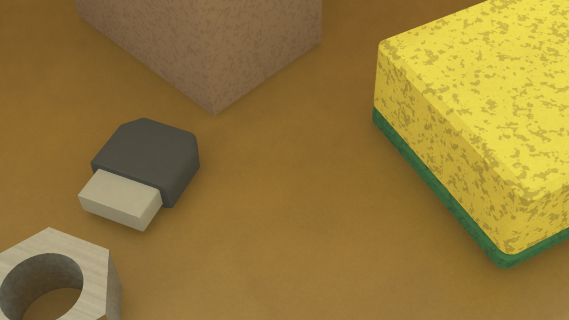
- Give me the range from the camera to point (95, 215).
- The camera is 21.4 cm from point (95, 215).
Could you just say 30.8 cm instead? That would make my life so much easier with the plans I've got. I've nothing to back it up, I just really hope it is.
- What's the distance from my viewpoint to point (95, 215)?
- The depth is 21.4 cm.
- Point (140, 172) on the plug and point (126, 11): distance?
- 6.3 cm or so.
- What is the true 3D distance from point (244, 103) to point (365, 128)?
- Close to 4.1 cm.
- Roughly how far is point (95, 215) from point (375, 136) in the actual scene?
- Close to 8.9 cm.
